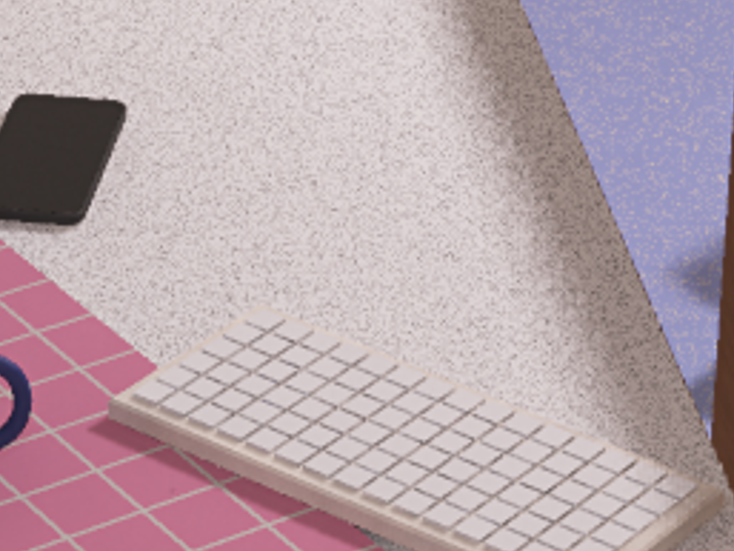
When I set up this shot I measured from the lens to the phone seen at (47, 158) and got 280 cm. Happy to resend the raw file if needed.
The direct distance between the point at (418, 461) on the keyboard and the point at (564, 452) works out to 9 cm.
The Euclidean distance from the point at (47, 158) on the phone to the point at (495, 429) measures 45 cm.
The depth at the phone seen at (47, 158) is 280 cm.
